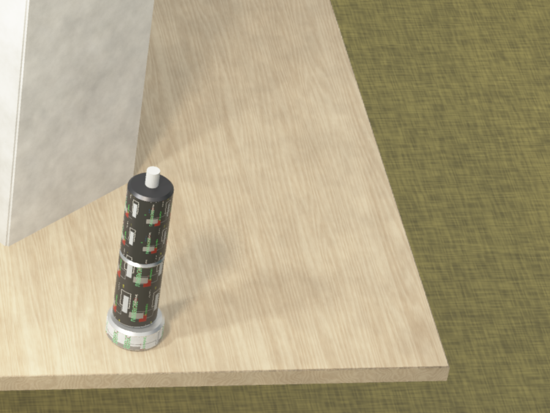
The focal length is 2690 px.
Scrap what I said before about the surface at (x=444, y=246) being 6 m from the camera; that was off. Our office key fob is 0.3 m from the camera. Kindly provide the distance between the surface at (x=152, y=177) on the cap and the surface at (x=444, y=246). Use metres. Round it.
Around 1.6 m.

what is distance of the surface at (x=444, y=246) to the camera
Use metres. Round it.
Around 5.3 m.

